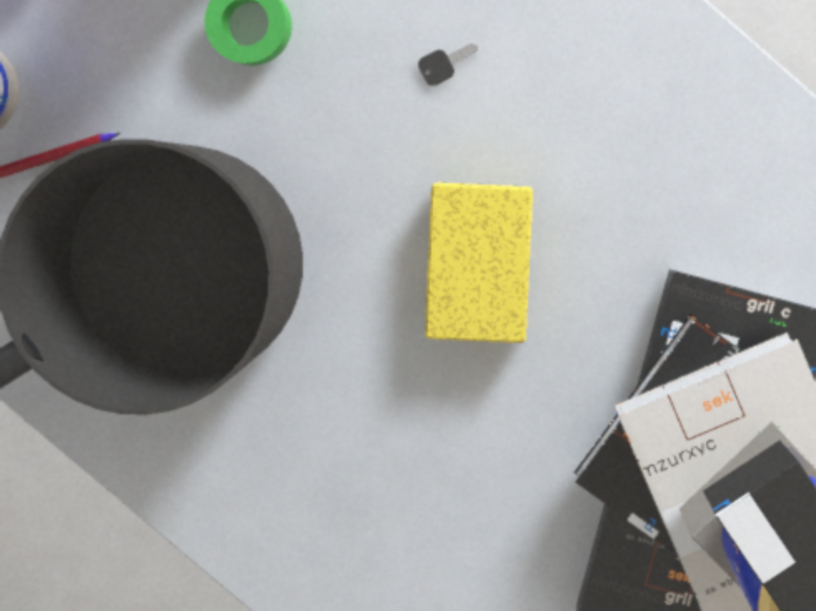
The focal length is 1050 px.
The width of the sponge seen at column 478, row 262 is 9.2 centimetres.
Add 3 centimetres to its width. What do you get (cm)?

12.2 centimetres

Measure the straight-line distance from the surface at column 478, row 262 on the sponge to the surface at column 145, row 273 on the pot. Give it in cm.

32.3 centimetres

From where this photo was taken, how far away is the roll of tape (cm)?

97.7 centimetres

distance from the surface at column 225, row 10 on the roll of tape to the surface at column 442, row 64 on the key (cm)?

20.6 centimetres

